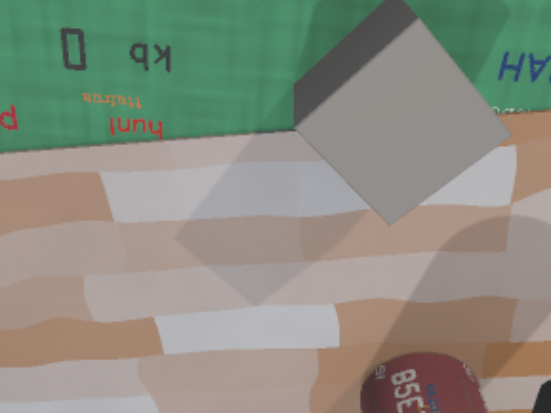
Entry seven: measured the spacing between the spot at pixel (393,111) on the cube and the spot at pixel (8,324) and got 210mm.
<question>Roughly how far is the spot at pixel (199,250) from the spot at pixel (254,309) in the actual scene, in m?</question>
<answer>around 0.039 metres</answer>
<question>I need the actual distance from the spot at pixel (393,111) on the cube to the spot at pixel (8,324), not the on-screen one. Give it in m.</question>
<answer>0.21 metres</answer>
